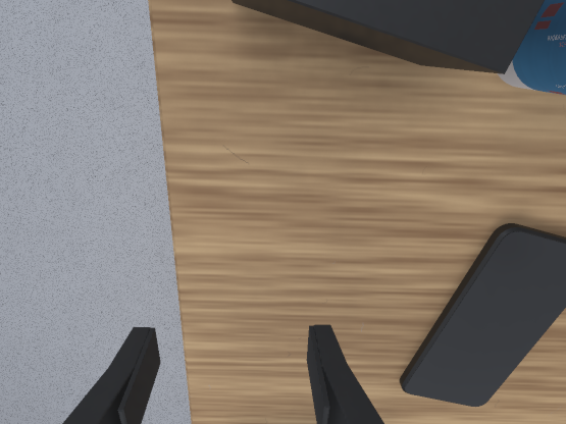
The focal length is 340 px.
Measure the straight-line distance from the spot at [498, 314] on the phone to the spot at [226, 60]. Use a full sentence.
A string stretched from the spot at [498, 314] on the phone to the spot at [226, 60] would measure 225 mm.

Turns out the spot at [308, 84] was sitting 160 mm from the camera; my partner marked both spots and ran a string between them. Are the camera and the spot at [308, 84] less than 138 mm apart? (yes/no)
No.

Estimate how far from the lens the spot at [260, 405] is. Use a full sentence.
The spot at [260, 405] has a depth from the camera of 255 mm.

